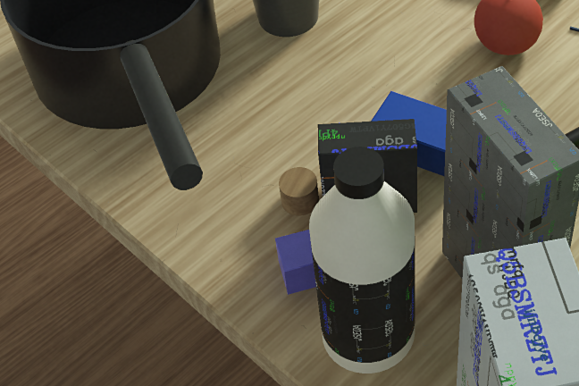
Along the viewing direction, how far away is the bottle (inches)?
25.1
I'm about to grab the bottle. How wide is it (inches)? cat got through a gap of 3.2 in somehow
2.5
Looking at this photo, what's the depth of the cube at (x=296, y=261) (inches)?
29.9
